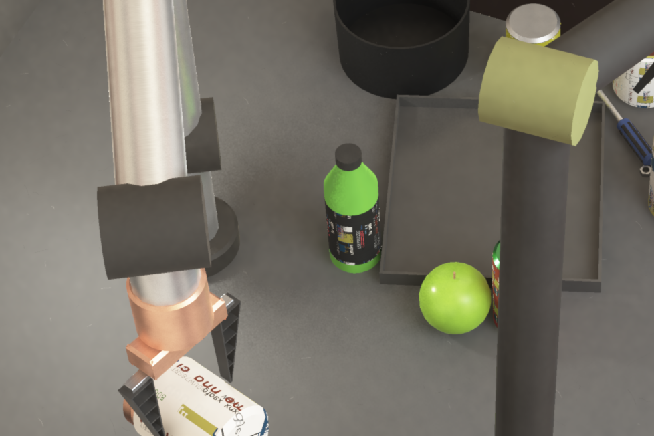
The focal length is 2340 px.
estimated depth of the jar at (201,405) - 2.21 m.
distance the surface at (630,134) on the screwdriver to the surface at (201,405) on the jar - 0.83 m.
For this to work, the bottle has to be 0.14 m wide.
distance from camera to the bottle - 2.65 m.
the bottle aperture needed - 0.06 m.
